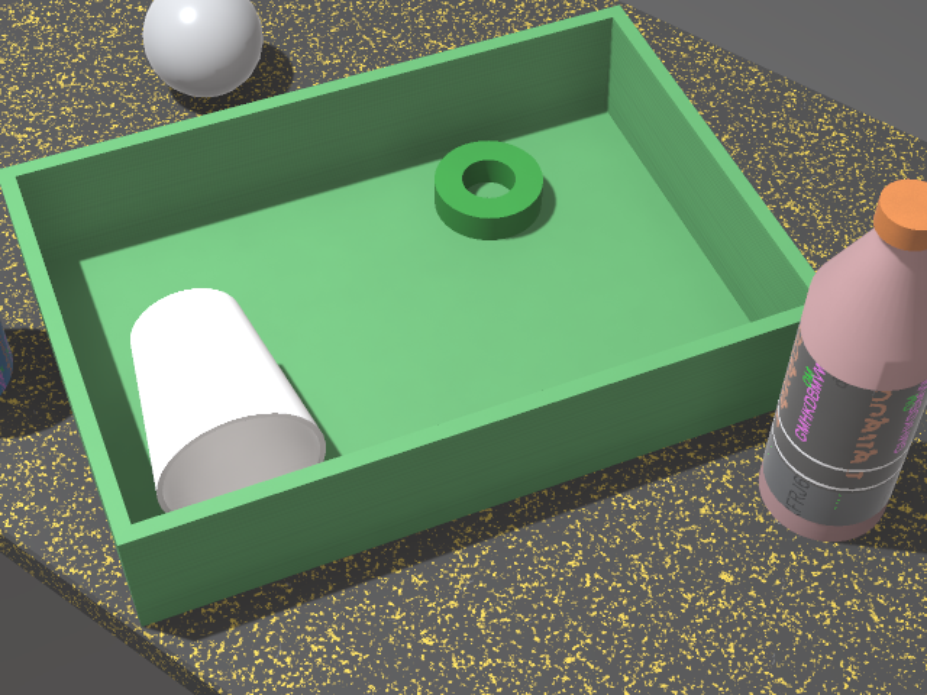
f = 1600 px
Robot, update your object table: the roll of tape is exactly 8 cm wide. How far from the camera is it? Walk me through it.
Physical size = 8.0 cm (from the question)
Opposite edges: (435, 190), (542, 190)
Size in pixels = 542 - 435 = 107 px
Depth = focal length * physical size / size in pixels = 1600 * 8.0 / 107 = 119.6 cm
